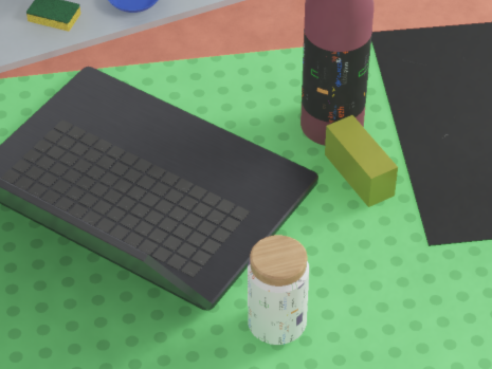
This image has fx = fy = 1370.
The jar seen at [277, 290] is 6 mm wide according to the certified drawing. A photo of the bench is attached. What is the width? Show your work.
6 mm can't be right, so I'll go by the picture.
Distance ≈ 135.7 cm
Edge pixels: (248, 290), (307, 290)
Span in pixels = 307 - 248 = 59 px
True span = distance × span in pixels / focal length = 135.7 × 59 / 1370 = 5.8 cm
